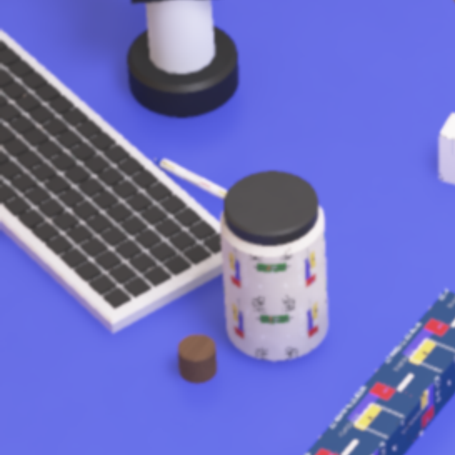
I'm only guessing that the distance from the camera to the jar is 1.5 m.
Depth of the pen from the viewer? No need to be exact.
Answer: 3 m
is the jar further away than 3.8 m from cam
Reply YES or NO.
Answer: NO
